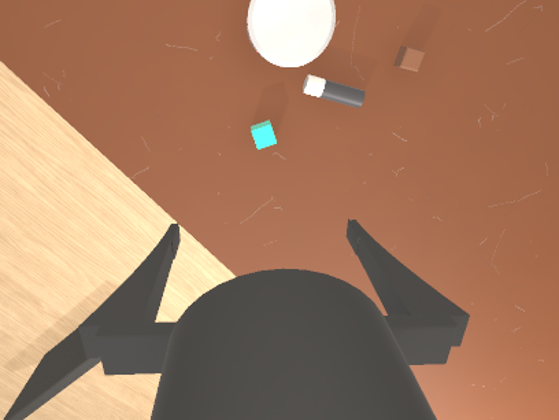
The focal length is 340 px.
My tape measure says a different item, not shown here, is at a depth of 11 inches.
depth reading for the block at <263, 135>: 15.9 inches
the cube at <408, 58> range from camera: 15.1 inches
